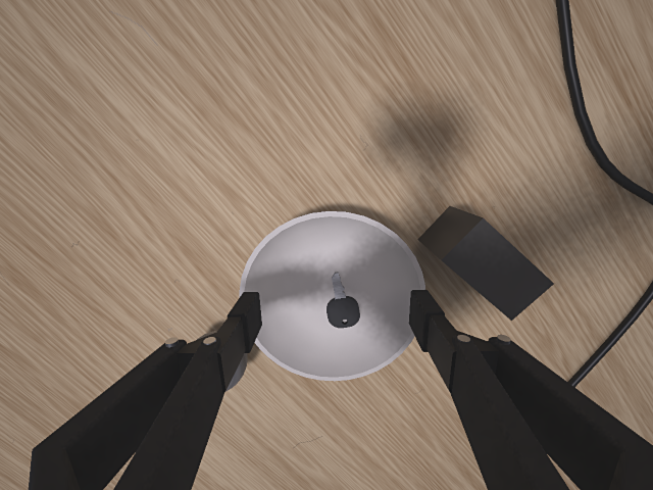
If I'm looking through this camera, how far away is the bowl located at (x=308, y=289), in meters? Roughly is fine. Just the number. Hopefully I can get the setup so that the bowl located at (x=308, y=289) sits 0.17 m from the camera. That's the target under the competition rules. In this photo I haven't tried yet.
0.19
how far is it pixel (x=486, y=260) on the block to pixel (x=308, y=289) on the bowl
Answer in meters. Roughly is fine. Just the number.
0.11
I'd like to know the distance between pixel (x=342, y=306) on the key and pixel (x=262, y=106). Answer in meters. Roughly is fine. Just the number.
0.13
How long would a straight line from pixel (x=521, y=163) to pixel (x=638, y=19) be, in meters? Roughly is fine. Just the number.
0.09
